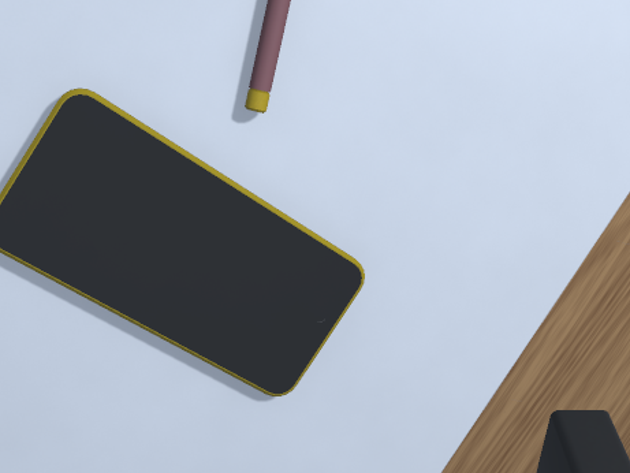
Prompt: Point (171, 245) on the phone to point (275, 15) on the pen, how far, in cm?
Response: approximately 10.1 centimetres

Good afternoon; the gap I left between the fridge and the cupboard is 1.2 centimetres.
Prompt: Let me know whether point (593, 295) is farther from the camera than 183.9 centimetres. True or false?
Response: false

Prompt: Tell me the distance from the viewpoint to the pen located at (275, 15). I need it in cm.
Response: approximately 30.7 centimetres

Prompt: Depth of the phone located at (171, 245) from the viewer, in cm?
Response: approximately 31.7 centimetres

